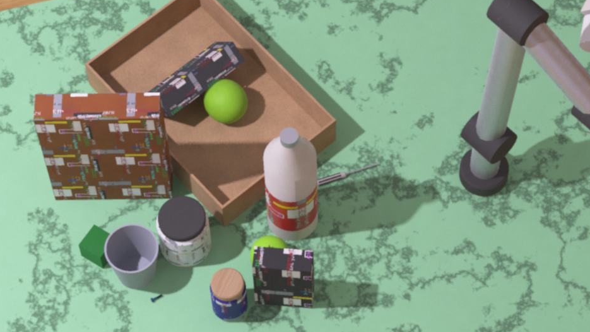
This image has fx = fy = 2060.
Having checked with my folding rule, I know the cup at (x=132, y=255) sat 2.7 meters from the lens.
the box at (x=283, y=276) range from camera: 2.6 meters
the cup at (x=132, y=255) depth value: 2.7 meters
